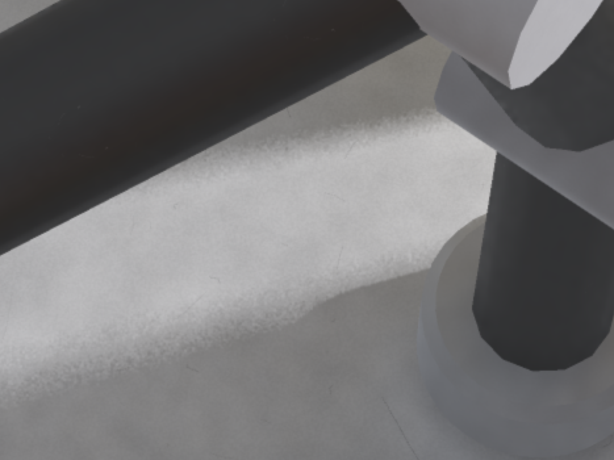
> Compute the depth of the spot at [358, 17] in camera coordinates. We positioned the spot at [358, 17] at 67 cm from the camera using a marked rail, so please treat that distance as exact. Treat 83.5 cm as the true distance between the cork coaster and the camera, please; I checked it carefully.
67 cm.
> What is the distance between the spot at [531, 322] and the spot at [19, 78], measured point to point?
Approximately 29.1 cm.
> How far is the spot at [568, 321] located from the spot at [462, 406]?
Approximately 5.3 cm.
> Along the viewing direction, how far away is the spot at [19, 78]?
Approximately 69.3 cm.
